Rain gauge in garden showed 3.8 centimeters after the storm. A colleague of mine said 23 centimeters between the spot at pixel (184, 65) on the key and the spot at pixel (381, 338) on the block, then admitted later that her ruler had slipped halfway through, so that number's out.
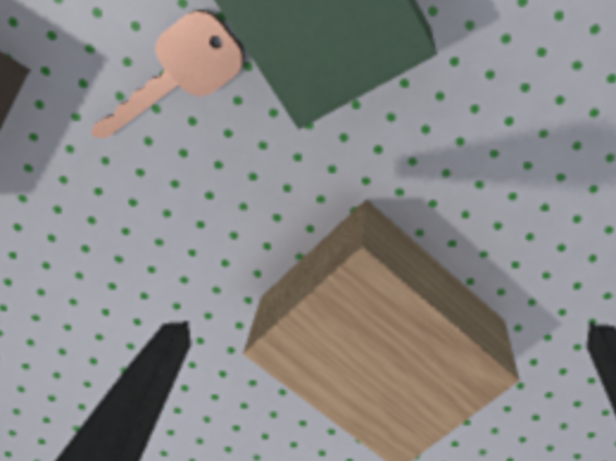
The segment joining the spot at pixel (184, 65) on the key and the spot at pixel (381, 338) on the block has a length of 10 centimeters.
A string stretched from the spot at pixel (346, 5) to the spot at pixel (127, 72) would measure 8.1 centimeters.
